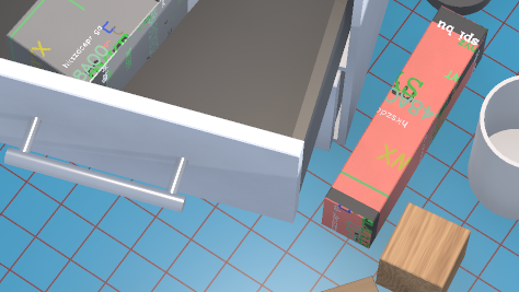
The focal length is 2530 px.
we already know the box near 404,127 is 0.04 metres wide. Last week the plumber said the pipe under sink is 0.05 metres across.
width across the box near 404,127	0.04 metres.
